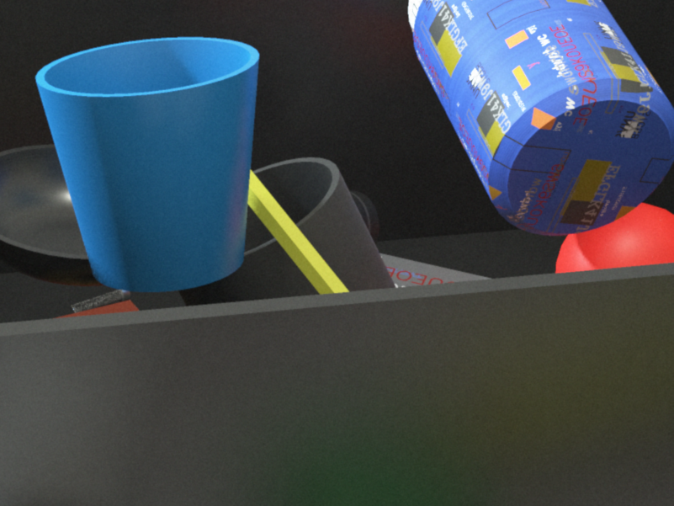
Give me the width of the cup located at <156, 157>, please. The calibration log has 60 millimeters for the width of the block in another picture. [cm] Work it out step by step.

Depth ≈ 65.4 cm
Edge pixels: (64, 174), (250, 156)
Size in pixels = √((250 − 64)² + (174 − 156)²) = 187 px
Focal length ≈ 1860 px
Real size = depth × size in pixels / focal length = 65.4 × 187 / 1860 = 6.6 cm
